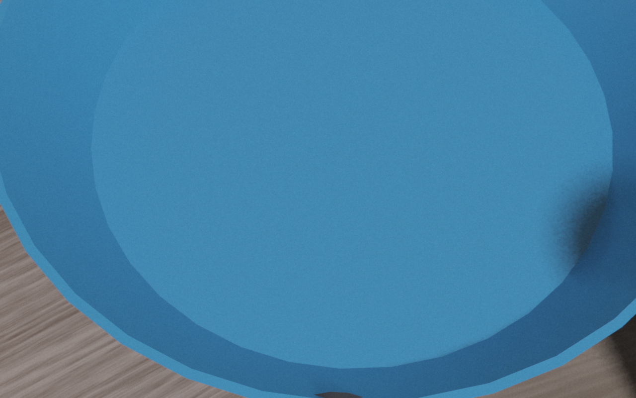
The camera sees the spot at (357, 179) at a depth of 34.5 cm.
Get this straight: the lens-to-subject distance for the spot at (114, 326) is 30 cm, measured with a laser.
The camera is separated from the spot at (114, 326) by 30 cm.
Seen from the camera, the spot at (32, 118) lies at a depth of 35.9 cm.
